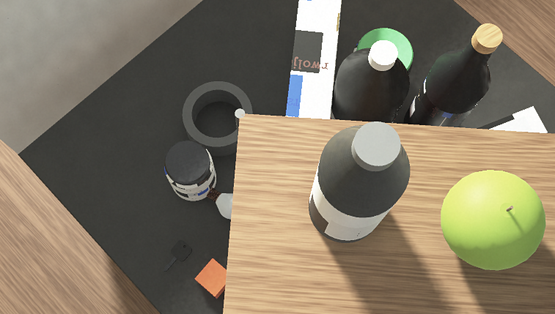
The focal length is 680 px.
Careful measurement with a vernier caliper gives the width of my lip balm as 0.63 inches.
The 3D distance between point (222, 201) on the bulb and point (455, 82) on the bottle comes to 14.4 inches.
